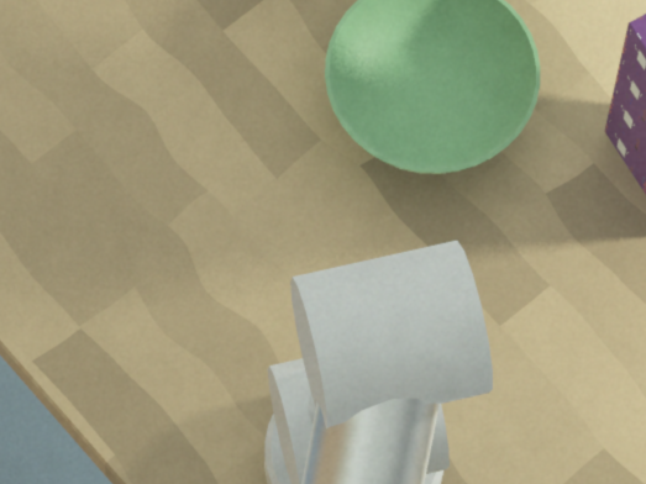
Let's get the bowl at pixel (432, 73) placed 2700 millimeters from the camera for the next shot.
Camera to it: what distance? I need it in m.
3.05 m

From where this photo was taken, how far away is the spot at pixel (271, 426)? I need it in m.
2.93 m

